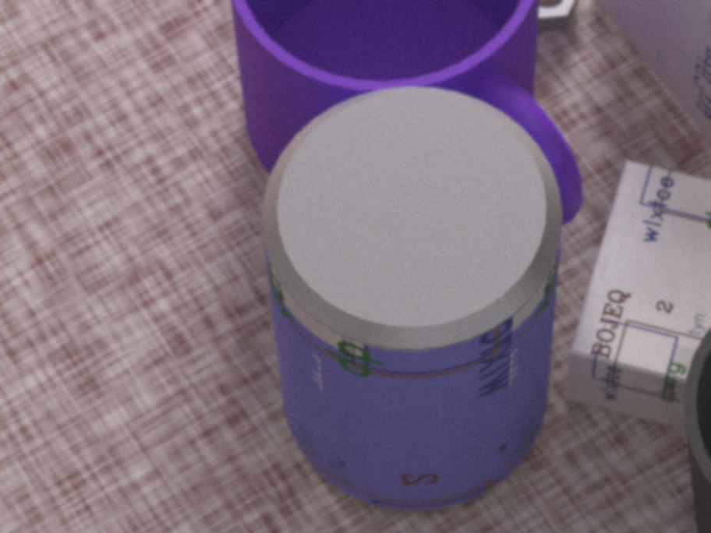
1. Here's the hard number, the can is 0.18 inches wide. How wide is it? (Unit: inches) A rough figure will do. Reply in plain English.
Roughly 3 inches. The 0.18 inches figure must have the wrong number or unit.
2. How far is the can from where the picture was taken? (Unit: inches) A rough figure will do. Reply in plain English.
26 inches, roughly.
